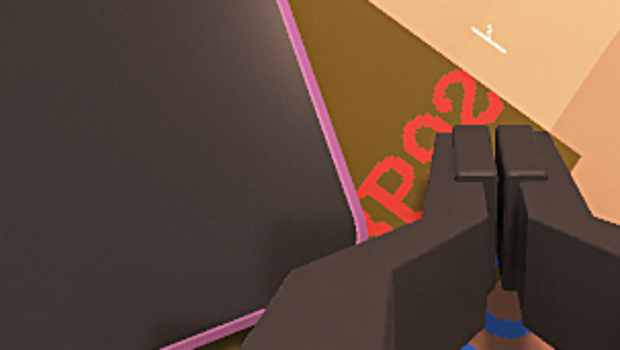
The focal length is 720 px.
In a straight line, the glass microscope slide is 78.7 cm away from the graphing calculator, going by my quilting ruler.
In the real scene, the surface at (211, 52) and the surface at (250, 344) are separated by 7.4 cm, point to point.
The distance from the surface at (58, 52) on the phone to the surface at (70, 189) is 2.5 cm.
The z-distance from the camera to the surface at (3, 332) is 13.3 cm.
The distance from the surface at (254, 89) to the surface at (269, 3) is 1.7 cm.
